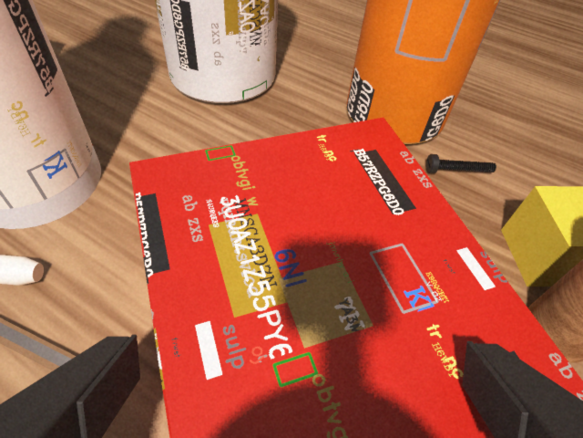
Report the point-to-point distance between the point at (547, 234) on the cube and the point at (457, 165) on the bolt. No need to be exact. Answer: 7 cm
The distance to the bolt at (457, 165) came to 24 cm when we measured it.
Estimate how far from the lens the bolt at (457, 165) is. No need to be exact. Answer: 24 cm
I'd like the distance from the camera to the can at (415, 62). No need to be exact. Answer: 21 cm
